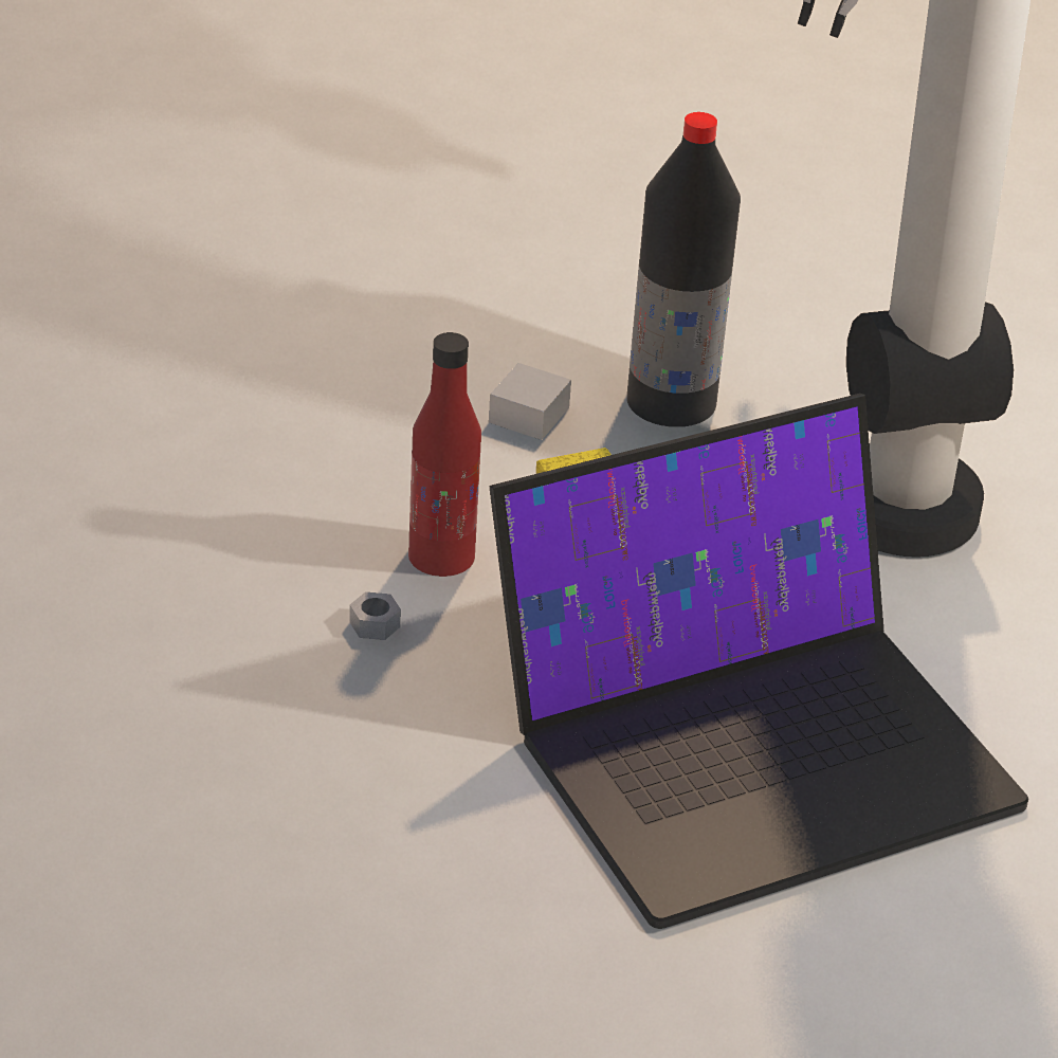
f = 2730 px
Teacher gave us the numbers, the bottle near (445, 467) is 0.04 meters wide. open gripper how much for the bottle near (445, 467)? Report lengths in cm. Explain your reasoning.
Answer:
Physical size = 4.0 cm (your figure)
No estimate is needed, so the answer is 4.0 cm.
